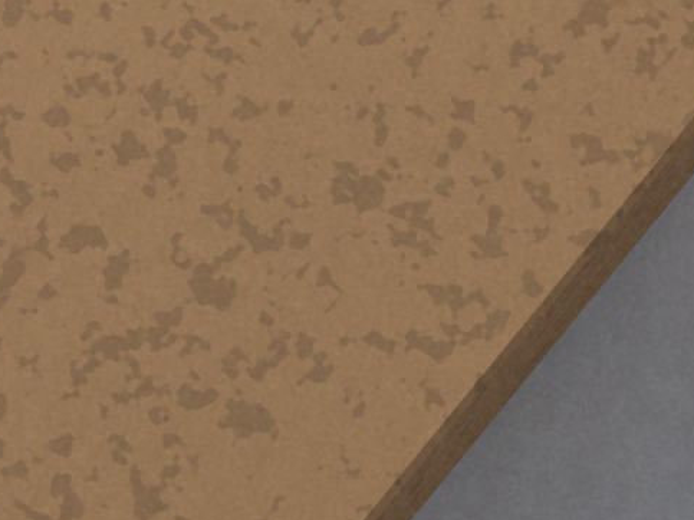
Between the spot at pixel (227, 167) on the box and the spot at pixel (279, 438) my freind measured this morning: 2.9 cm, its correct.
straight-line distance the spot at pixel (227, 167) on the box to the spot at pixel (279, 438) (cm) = 2.9
